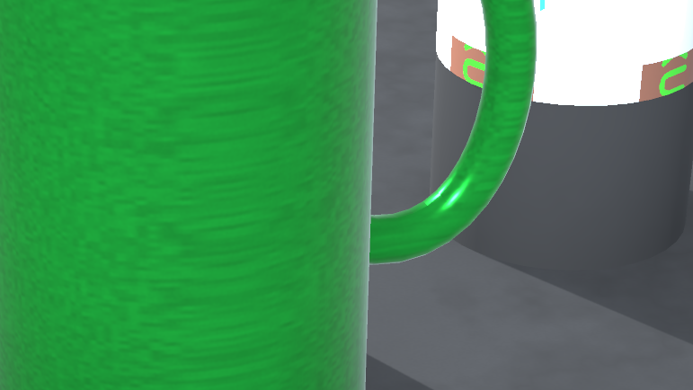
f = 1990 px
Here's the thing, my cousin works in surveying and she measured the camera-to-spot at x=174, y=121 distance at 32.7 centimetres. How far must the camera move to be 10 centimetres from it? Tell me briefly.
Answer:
That comes to 22.7 centimetres.
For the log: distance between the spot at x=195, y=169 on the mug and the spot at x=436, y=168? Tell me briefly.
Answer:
I get 13.4 centimetres.
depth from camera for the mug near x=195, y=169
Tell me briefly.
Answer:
It's 33.1 centimetres away.
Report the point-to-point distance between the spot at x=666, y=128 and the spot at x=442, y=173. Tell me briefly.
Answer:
I get 5.2 centimetres.
